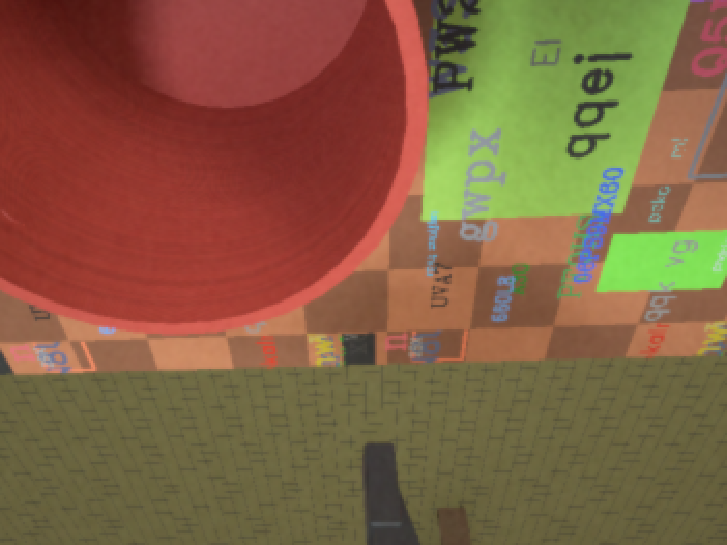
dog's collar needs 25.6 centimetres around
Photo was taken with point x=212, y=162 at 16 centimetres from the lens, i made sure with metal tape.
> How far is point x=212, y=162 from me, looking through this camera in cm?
16 centimetres
